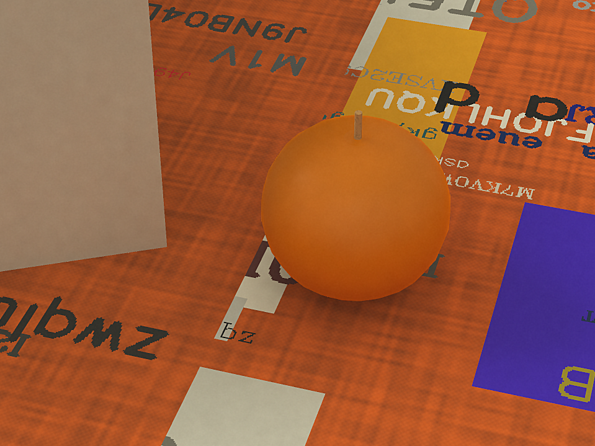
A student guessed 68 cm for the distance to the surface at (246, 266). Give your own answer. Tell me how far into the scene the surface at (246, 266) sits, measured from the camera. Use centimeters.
Roughly 52.5 cm from the viewpoint.
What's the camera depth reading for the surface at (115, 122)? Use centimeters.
Depth: 49.5 cm.
